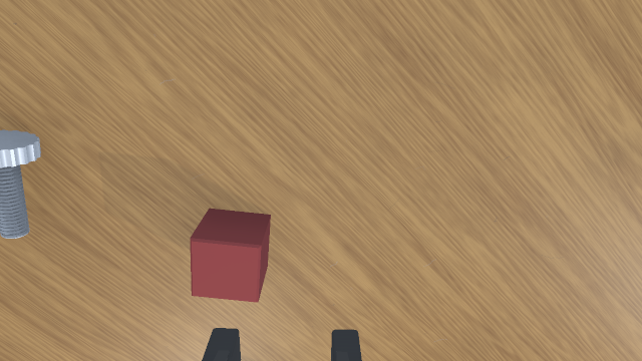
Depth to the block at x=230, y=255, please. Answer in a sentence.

The camera is 0.24 m from the block at x=230, y=255.

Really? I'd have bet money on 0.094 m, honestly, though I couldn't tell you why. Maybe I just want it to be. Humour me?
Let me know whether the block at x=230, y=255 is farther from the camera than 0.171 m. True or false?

true

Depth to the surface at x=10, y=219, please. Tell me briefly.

Looks like 0.254 m.

